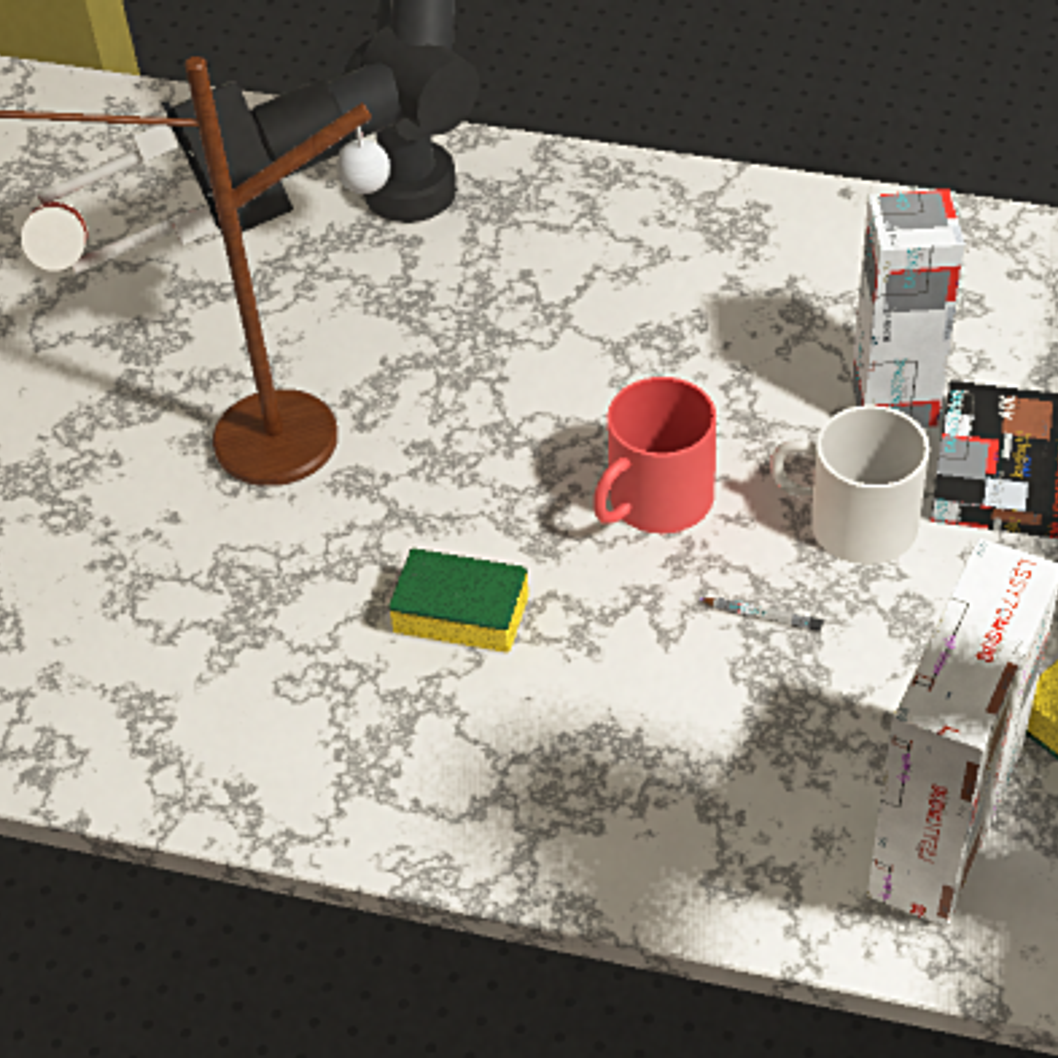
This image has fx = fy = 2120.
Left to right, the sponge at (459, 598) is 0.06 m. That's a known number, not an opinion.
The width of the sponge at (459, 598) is 0.06 m.
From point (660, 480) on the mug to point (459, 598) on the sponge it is 0.16 m.
